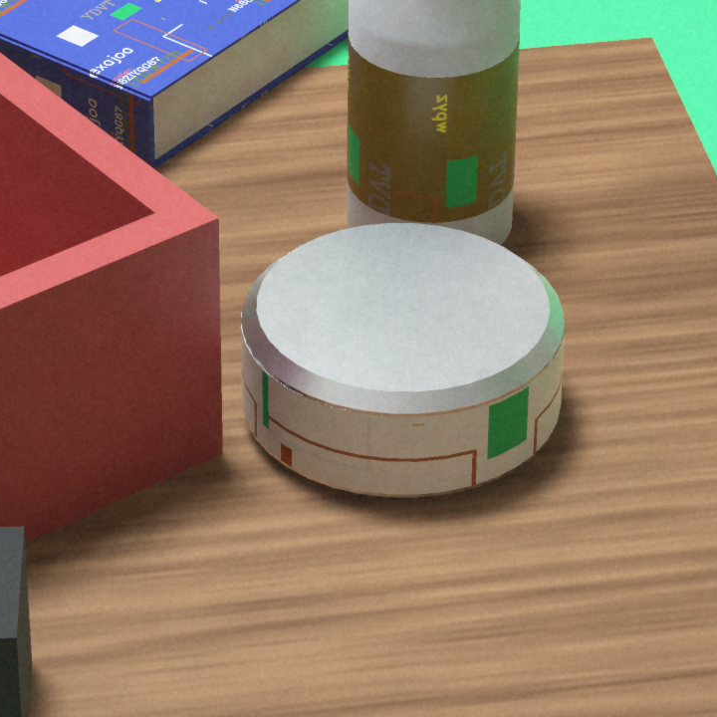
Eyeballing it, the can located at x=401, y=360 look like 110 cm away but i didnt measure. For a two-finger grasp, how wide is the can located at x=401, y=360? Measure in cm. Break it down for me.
Depth ≈ 94.4 cm
Opposite edges: (242, 361), (562, 361)
Apparent size = 562 - 242 = 320 px
Focal length ≈ 3630 px
Real size = depth · apparent size / focal length = 94.4 · 320 / 3630 = 8.3 cm
